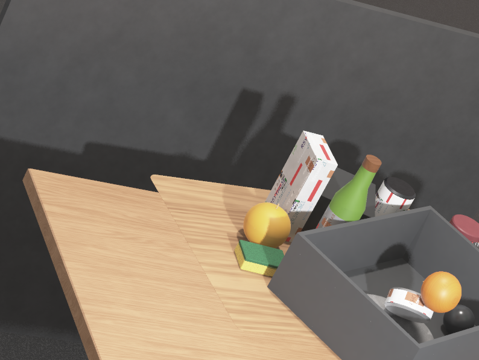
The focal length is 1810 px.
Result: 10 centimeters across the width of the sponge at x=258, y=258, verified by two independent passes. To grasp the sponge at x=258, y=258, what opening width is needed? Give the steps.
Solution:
Physical size = 10.0 cm, as given
No estimate is needed, so the answer is 10.0 cm.
